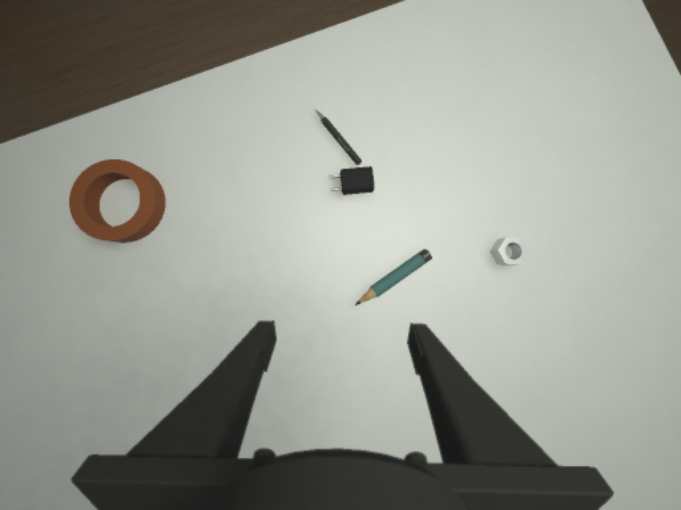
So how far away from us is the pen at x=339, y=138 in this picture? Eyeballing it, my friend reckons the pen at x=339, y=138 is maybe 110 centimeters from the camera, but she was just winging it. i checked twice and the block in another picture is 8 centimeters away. Approximately 39 centimeters.
